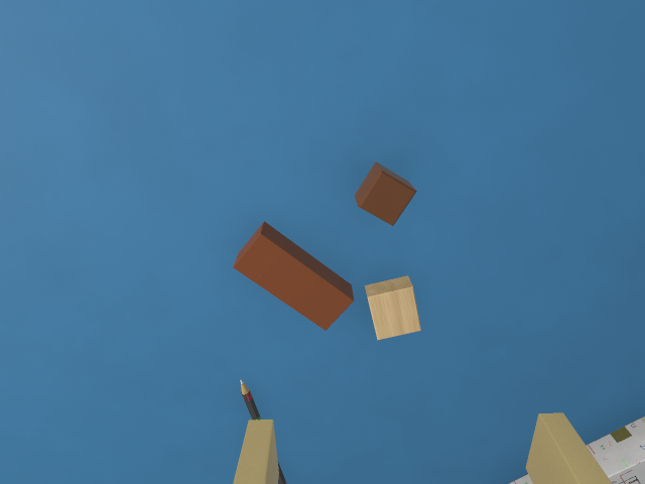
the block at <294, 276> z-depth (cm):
29.3
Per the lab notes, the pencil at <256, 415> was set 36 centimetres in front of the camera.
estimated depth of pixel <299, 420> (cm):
37.2
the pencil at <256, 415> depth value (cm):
36
